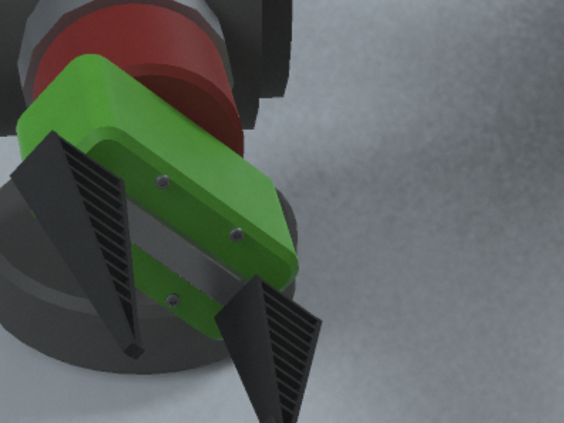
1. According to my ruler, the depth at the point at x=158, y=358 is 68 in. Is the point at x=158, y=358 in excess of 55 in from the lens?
Yes.
